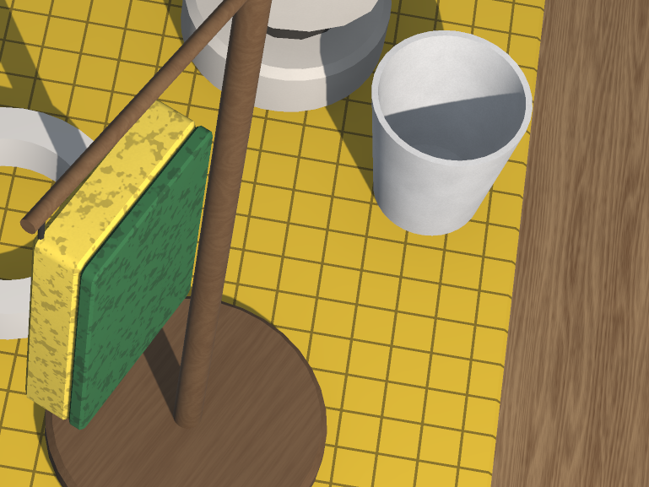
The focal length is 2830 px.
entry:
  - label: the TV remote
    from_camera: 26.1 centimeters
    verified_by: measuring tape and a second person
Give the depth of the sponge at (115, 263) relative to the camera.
around 92.9 centimeters
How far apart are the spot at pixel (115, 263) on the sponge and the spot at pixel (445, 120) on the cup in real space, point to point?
around 44.8 centimeters
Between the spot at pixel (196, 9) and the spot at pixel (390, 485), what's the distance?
around 25.2 centimeters
